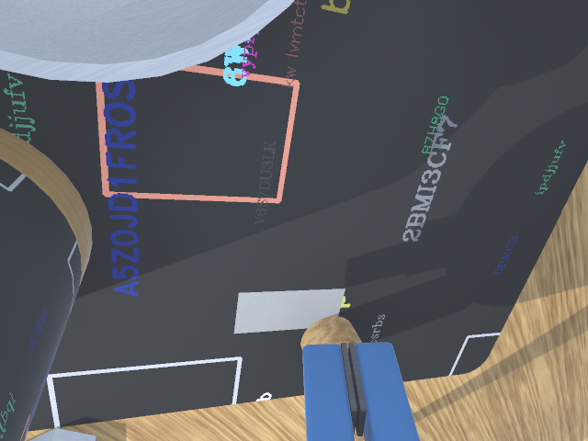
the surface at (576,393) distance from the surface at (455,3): 0.257 metres.
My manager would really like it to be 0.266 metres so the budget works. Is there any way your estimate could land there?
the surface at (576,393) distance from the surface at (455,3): 0.257 metres.
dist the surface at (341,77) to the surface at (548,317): 0.171 metres.
